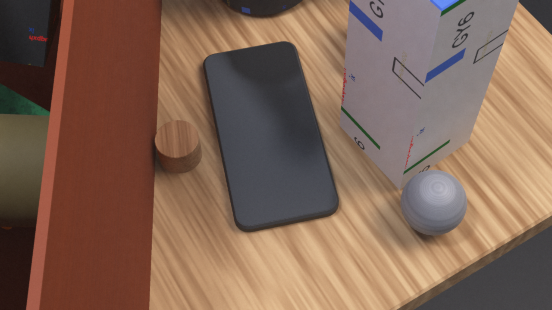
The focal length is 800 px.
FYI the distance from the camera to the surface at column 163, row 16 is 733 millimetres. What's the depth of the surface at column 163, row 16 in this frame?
733 millimetres

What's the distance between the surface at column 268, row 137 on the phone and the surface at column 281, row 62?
77 millimetres

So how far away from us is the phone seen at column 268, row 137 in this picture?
654 millimetres

